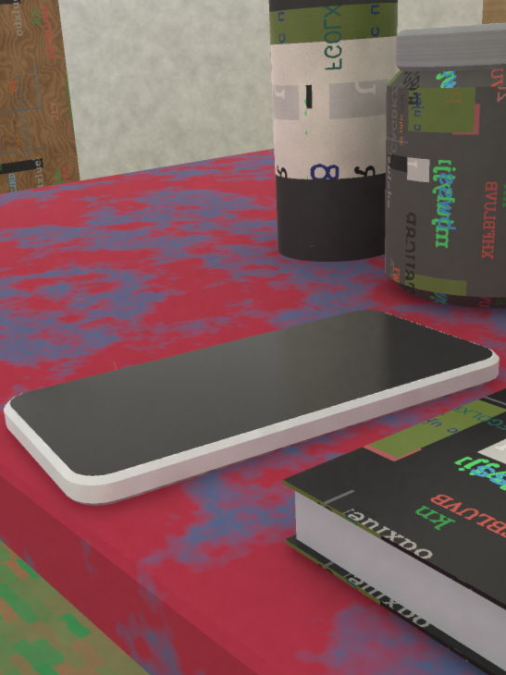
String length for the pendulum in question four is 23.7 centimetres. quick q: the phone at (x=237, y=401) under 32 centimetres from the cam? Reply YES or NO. YES
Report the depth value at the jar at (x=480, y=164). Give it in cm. 31.8
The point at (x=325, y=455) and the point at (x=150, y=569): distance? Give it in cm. 6.6
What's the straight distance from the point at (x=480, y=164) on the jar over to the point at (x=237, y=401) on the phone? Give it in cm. 13.8
